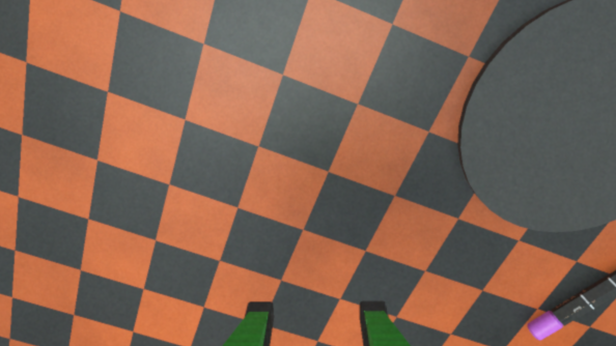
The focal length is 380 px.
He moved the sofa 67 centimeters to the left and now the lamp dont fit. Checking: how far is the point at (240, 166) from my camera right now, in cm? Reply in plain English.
The camera sees the point at (240, 166) at a depth of 16.4 centimeters.
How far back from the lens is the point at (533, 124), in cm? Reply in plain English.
The camera depth at the point at (533, 124) is 14.7 centimeters.
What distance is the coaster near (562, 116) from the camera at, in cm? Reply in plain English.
The depth of the coaster near (562, 116) is 14.5 centimeters.
